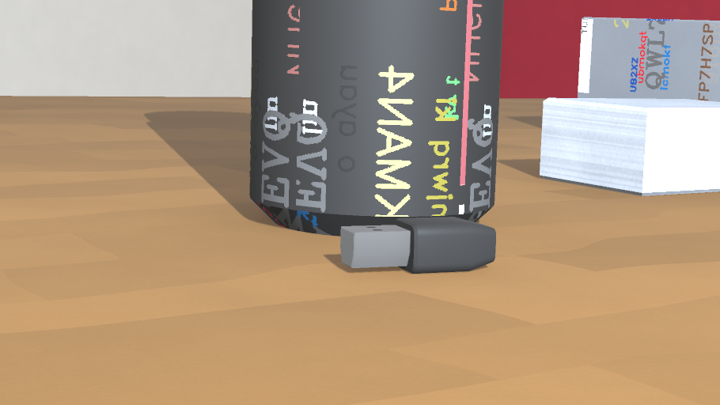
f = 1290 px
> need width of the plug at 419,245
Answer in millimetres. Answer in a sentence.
It's about 11 millimeters across.
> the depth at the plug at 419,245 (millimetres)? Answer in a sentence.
The depth is 254 millimeters.
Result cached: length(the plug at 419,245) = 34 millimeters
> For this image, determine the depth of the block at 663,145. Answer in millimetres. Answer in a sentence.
That's 432 millimeters.
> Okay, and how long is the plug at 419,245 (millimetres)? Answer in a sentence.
That's given as 34 millimeters.
